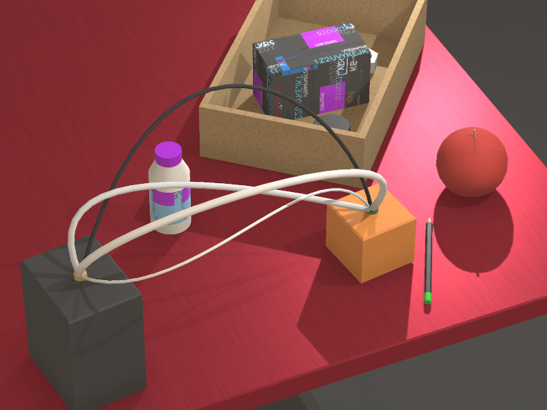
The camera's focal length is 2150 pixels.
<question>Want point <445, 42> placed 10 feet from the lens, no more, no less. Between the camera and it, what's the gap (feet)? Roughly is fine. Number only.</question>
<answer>12</answer>
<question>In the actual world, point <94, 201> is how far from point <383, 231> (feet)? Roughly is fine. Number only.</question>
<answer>1</answer>
